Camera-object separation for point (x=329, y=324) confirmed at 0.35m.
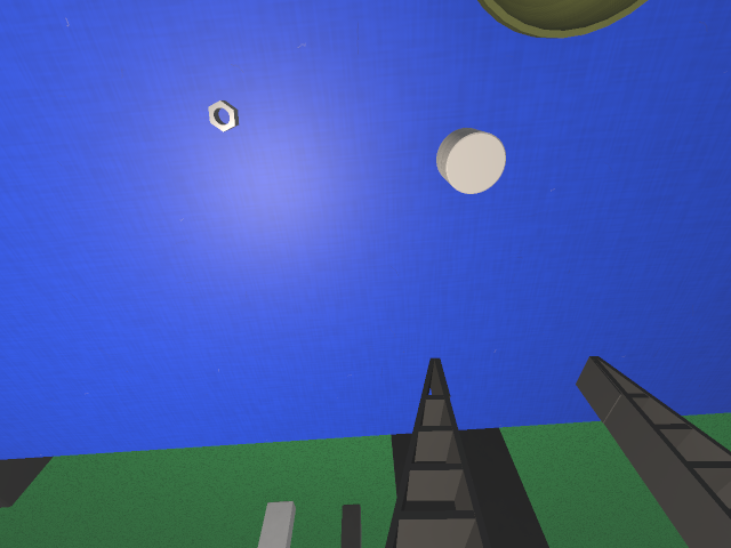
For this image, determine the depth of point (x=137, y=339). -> ~0.36m
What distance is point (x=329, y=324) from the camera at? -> 0.35m
